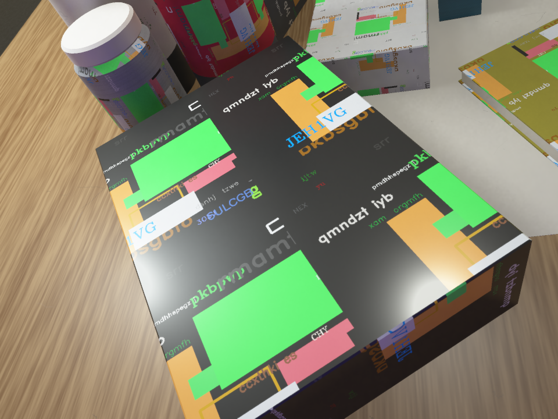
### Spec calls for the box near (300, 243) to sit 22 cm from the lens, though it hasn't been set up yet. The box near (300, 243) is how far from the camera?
Approximately 21.9 cm.

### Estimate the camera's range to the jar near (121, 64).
Approximately 31.7 cm.

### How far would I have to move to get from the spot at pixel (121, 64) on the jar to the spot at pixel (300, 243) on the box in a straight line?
Approximately 19.3 cm.

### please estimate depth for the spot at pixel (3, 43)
Approximately 250.5 cm.

